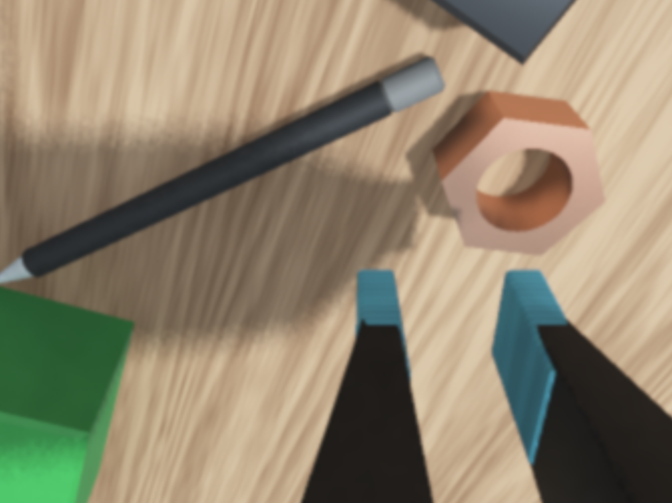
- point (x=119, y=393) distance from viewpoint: 19.9 cm
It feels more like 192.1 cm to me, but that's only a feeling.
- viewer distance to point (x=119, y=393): 19.9 cm
